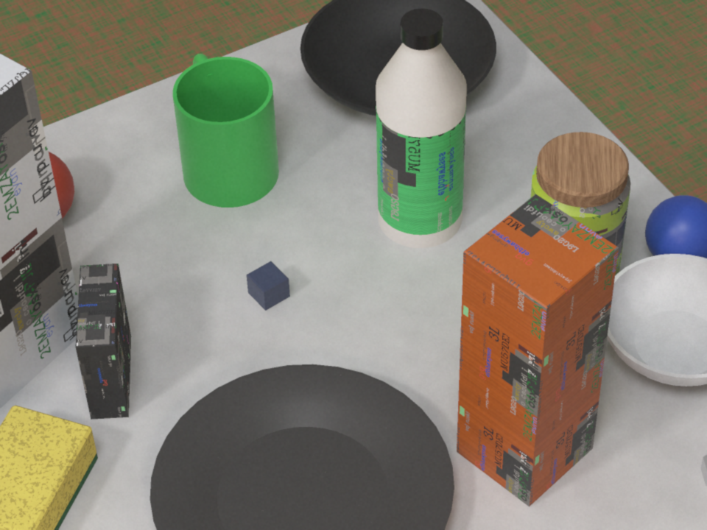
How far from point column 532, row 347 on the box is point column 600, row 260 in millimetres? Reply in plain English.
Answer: Somewhere around 68 millimeters.
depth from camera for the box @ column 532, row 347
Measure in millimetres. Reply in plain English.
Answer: Close to 1120 millimeters.
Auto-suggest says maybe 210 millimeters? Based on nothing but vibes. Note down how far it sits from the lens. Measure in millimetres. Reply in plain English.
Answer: 1120 millimeters from the camera.
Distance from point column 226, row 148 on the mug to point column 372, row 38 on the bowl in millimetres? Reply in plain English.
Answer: They're about 230 millimeters apart.
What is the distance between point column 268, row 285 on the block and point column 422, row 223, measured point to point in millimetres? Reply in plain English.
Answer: Estimated: 129 millimeters.
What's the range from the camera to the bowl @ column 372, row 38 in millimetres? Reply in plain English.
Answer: Depth: 1557 millimeters.
